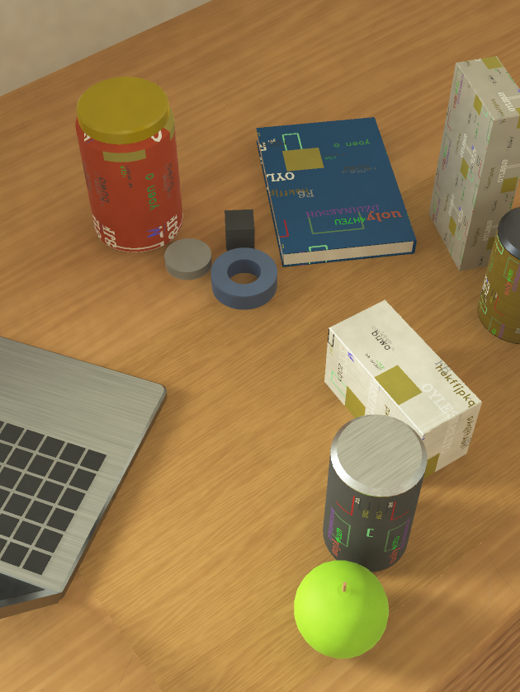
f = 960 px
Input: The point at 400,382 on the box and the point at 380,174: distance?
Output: As the crow flies, the point at 400,382 on the box to the point at 380,174 is 313 millimeters.
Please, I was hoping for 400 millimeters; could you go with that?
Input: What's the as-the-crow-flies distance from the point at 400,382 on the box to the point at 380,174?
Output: A straight line from the point at 400,382 on the box to the point at 380,174 would be 313 millimeters long.
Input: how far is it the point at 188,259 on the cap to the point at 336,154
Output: The straight-line distance between the point at 188,259 on the cap and the point at 336,154 is 208 millimeters.
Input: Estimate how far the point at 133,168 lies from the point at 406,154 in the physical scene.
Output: Taking depth into account, the point at 406,154 and the point at 133,168 are 330 millimeters apart.
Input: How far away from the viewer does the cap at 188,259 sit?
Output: The distance from the camera to the cap at 188,259 is 923 millimeters.
